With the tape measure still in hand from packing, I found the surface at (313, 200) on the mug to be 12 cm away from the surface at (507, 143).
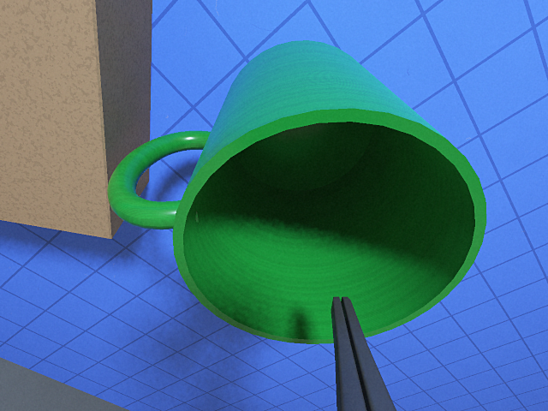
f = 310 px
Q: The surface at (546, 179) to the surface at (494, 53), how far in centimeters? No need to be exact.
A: 10
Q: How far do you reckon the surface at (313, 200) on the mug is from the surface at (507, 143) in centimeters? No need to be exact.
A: 12
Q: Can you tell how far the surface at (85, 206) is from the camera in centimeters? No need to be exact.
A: 14
